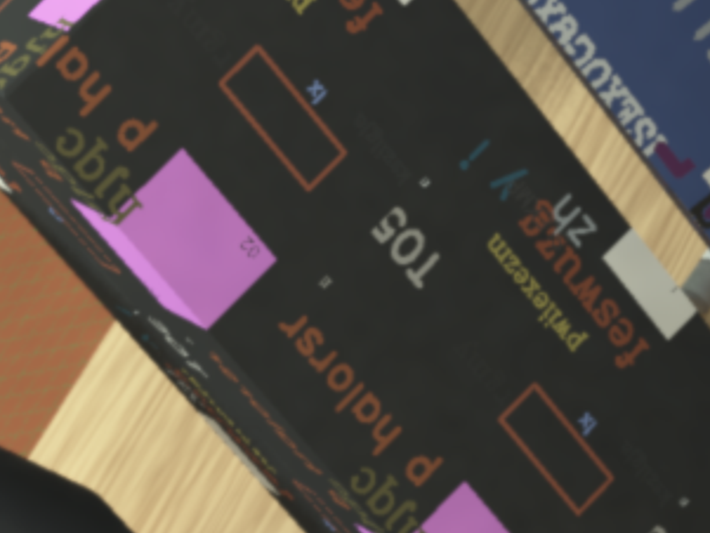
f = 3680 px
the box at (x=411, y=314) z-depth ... 610 mm
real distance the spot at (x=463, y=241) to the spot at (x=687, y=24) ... 52 mm
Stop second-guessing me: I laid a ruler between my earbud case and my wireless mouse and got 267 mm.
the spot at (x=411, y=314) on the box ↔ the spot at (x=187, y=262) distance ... 42 mm
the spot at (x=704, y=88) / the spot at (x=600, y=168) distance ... 268 mm
